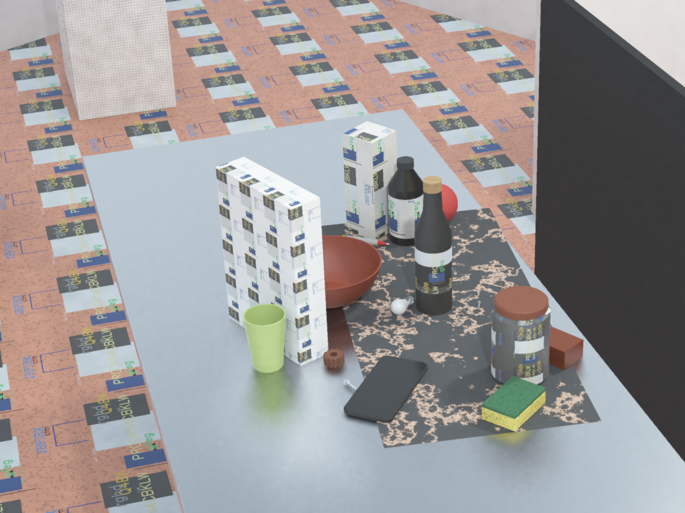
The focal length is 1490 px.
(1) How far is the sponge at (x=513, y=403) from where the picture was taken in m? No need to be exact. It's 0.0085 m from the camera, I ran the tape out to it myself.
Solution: It looks closer to 2.1 m, so I'd double-check that 0.0085 m.
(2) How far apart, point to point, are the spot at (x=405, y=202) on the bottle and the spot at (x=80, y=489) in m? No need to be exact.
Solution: 1.2 m
